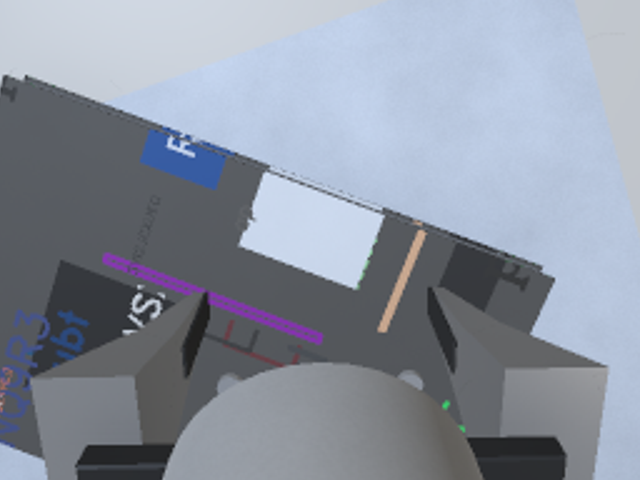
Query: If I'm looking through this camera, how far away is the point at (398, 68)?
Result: Around 17.3 cm.
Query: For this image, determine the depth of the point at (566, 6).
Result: Around 16.3 cm.
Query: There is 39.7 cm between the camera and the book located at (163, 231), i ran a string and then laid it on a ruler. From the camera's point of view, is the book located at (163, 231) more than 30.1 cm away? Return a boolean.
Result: True
